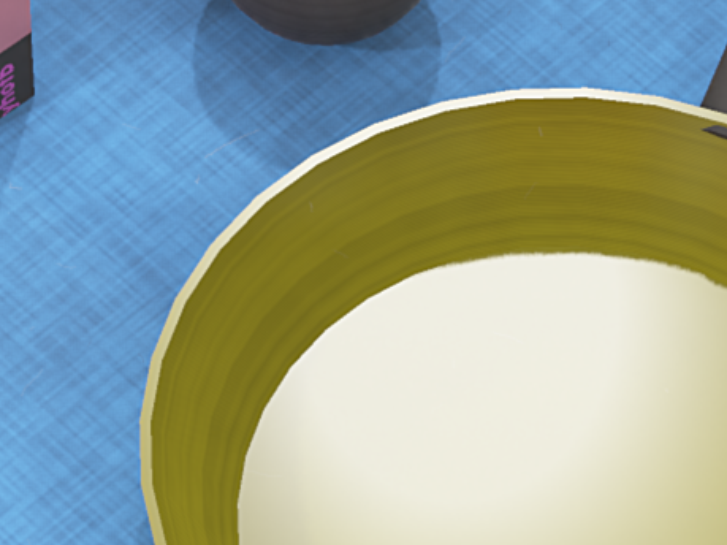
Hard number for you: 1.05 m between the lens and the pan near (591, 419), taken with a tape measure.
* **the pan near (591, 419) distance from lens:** 1.05 m
